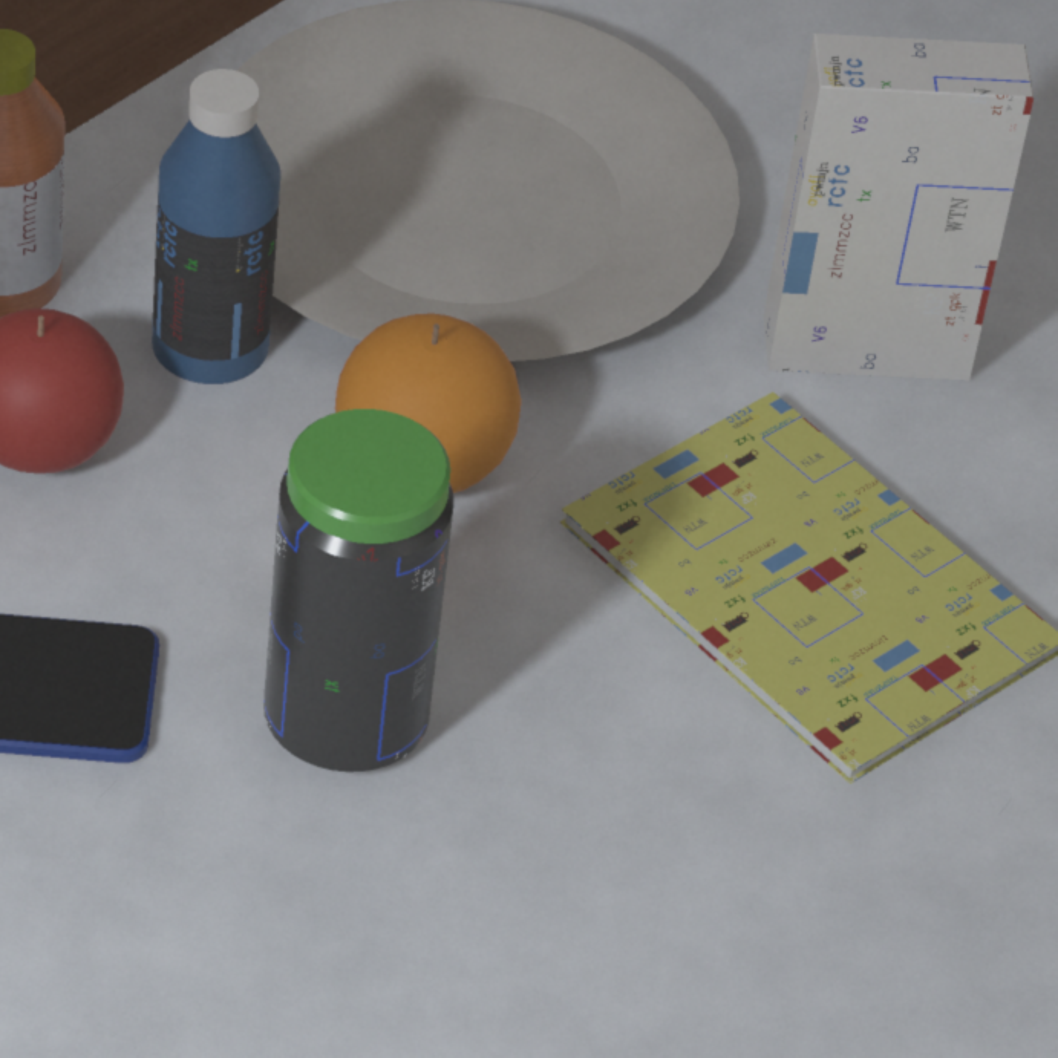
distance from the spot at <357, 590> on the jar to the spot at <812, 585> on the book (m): 0.26
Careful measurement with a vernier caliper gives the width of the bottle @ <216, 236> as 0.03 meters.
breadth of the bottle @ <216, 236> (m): 0.03
